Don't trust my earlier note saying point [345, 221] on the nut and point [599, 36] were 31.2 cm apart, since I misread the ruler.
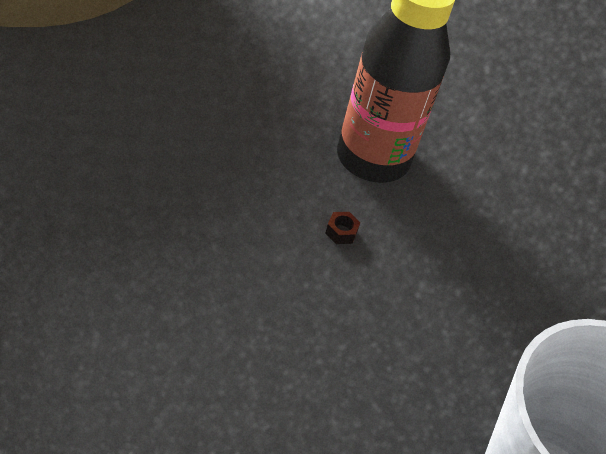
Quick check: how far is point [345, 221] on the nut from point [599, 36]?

28.6 cm

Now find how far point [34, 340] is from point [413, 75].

22.7 cm

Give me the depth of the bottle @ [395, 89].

44.6 cm

